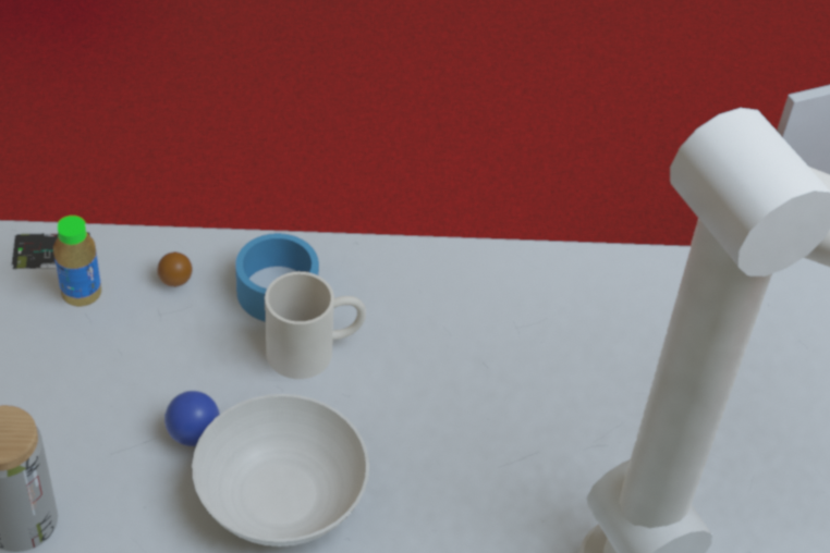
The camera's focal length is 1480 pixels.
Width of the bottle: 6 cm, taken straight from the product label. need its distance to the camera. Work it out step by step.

True size ≈ 6.0 cm (your figure)
Endpoints: (56, 264), (96, 258)
Apparent size = sqrt((96 - 56)^2 + (264 - 258)^2) = 40 px
Depth = focal length * true size / apparent size = 1480 * 6.0 / 40 = 222.0 cm
